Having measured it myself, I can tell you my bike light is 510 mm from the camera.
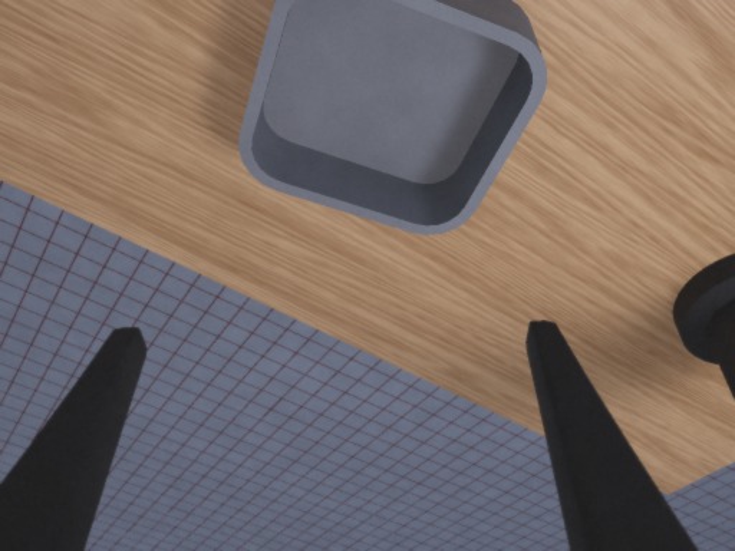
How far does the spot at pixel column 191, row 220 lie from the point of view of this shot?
398 mm.
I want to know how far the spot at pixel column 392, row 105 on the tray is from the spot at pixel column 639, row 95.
124 mm.
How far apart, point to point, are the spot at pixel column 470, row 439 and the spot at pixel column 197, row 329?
740 mm.
